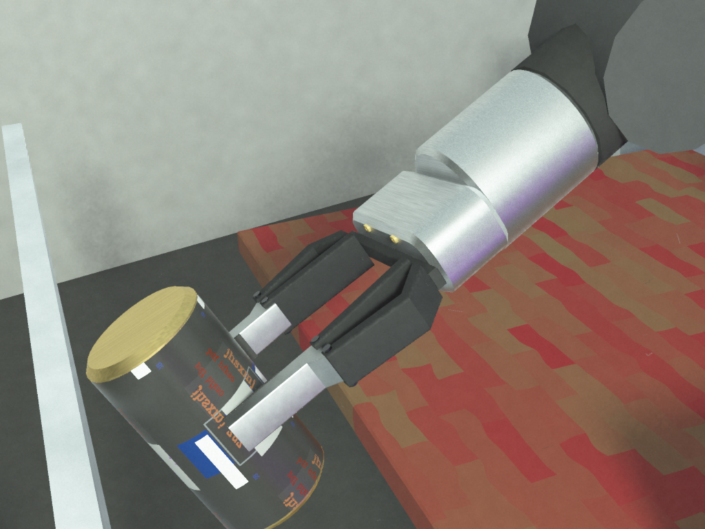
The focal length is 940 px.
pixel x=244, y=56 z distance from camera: 297.8 cm
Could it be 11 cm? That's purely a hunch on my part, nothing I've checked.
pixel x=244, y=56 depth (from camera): 297.8 cm
